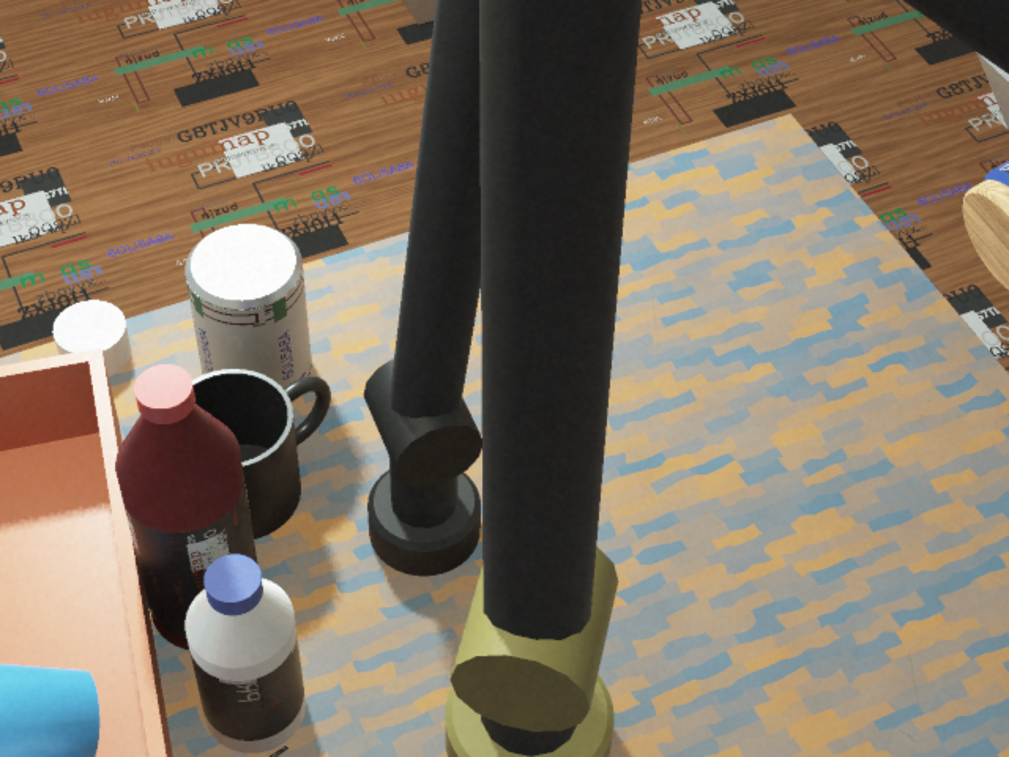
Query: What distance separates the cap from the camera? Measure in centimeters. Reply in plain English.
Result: Roughly 115.5 centimetres.
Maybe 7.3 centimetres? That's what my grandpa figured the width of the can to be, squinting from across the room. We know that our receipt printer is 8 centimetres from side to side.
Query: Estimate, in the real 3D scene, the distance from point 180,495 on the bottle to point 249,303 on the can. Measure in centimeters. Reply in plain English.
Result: It's about 18.6 centimetres.
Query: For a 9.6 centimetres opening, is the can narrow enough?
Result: Yes.
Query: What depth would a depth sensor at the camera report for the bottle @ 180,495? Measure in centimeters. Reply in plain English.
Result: It's about 91.7 centimetres away.
